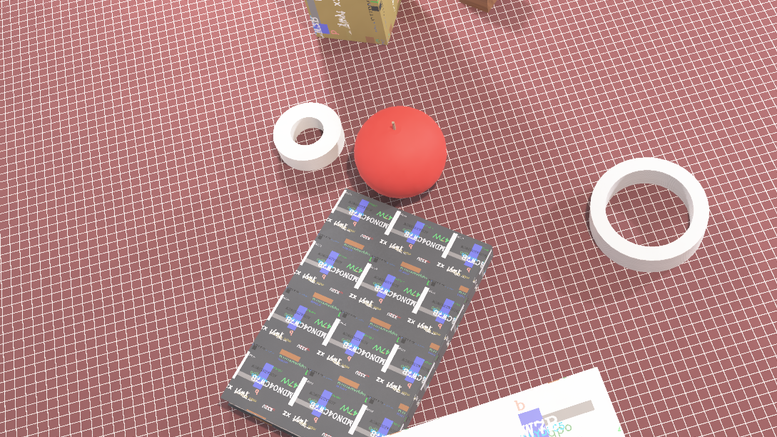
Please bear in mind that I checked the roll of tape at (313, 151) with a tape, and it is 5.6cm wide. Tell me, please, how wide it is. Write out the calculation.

Real size = 5.6 cm (as stated)
So the width is 5.6 cm.
